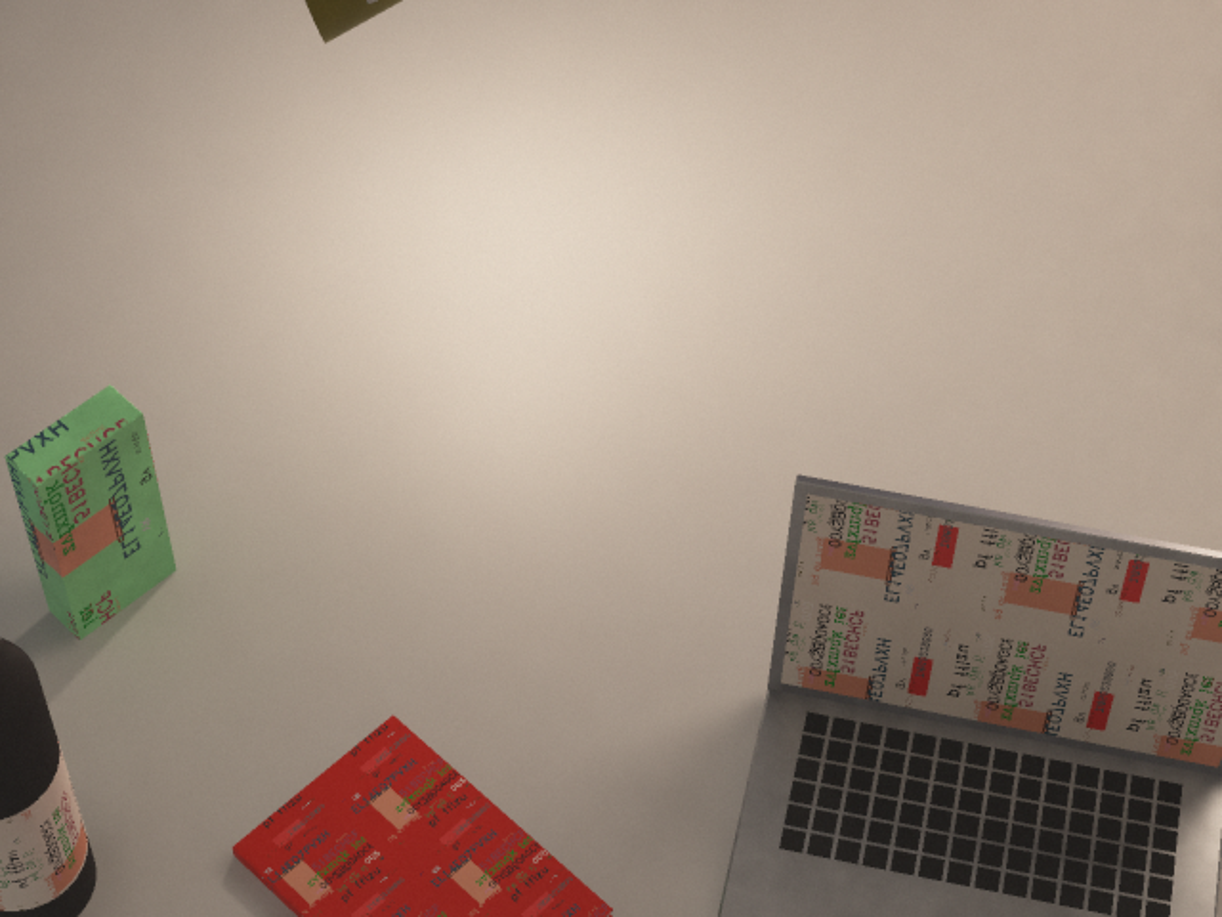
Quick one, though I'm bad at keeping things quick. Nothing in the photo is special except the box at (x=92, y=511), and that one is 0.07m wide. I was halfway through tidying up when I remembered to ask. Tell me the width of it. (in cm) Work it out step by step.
True size ≈ 7.0 cm (as stated)
No estimate is needed, so the answer is 7.0 cm.
